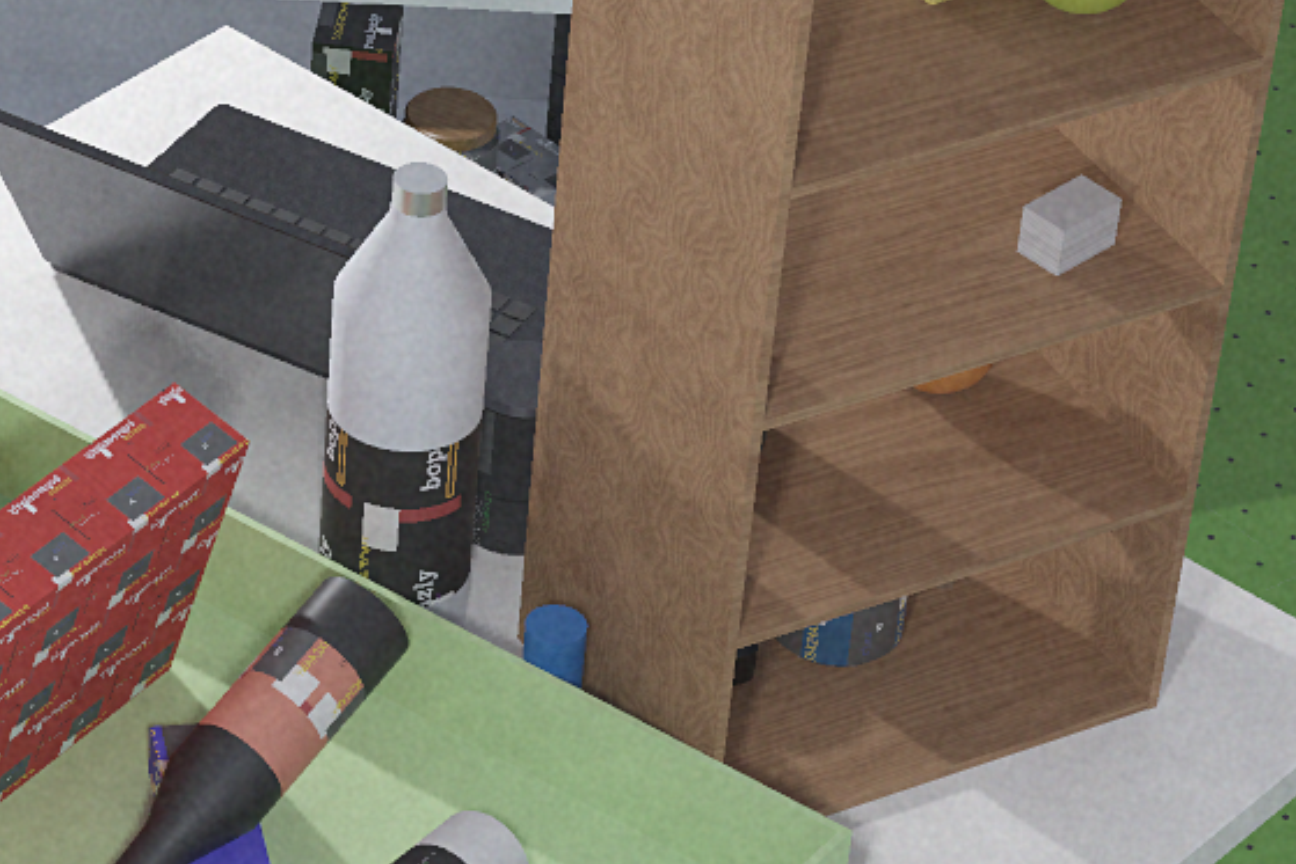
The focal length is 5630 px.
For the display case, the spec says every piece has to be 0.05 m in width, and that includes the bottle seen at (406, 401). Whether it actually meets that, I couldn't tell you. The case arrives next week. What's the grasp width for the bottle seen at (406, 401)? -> about 0.09 m
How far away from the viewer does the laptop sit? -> about 3.33 m
